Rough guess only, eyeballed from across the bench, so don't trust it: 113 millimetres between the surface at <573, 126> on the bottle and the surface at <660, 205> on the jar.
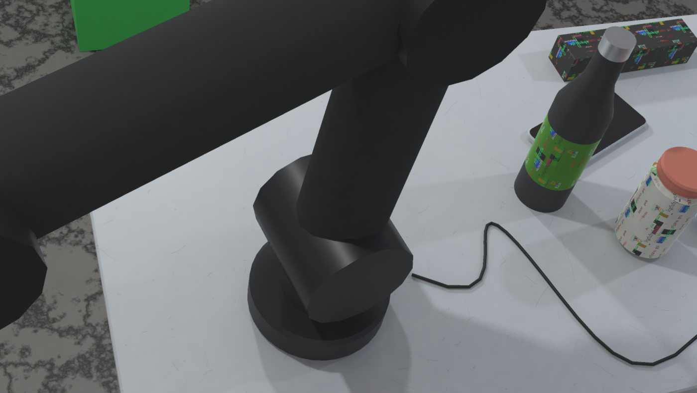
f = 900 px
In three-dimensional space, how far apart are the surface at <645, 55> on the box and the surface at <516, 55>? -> About 162 millimetres, straight-line.
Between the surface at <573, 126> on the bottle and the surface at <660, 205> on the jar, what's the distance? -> approx 122 millimetres
